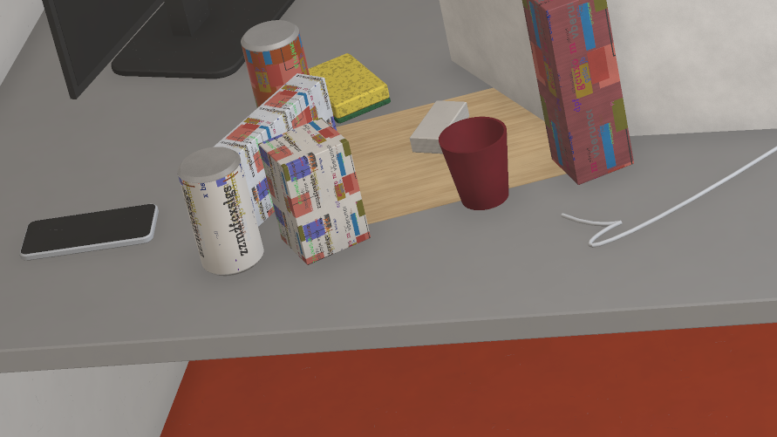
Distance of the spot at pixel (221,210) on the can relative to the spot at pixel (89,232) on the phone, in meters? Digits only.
0.22
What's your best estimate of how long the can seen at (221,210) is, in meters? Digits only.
0.13
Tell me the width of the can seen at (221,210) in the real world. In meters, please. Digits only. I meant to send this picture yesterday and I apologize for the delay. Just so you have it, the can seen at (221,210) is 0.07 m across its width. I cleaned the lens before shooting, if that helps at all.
0.07
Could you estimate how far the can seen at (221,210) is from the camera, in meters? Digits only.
2.92
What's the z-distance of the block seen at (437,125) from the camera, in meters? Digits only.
3.14
